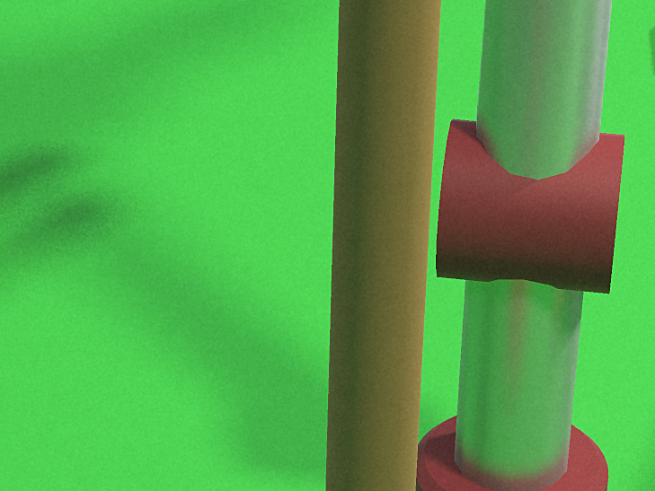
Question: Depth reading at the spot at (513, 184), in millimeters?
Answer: The depth is 856mm.

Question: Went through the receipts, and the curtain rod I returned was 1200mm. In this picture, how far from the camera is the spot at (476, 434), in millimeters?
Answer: The spot at (476, 434) sits about 917mm away.

